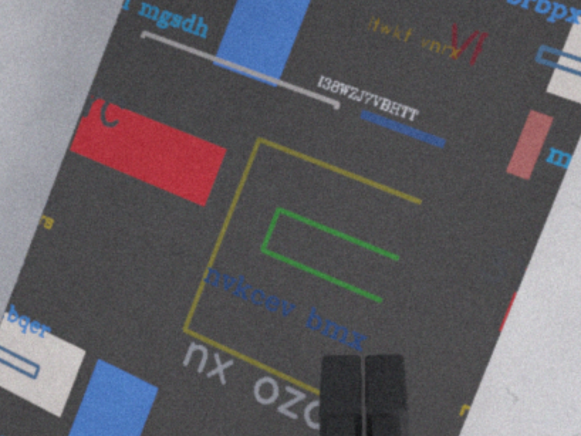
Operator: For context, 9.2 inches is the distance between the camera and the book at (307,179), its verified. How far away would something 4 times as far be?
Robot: That comes to 36.8 inches.
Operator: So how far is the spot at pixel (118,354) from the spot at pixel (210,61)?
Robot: It comes to 4 inches.
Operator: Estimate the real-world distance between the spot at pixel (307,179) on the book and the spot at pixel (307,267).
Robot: 1.1 inches
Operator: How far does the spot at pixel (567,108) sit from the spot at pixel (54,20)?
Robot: 7.9 inches
